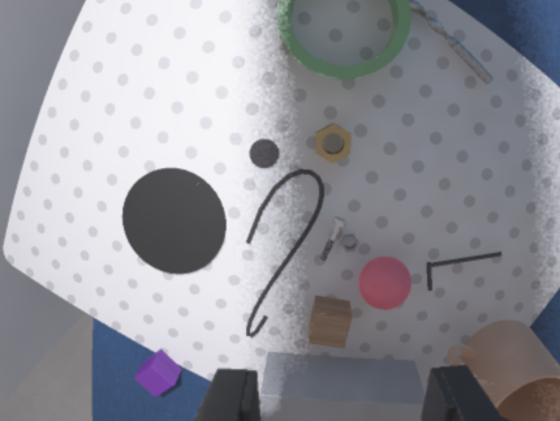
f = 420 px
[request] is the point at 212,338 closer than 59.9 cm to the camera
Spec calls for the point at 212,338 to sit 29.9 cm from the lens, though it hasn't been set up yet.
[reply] yes
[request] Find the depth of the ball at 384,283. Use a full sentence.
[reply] The scene depth at the ball at 384,283 is 30.5 cm.
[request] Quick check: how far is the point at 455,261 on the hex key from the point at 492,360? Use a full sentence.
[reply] The Euclidean distance from the point at 455,261 on the hex key to the point at 492,360 measures 9.2 cm.
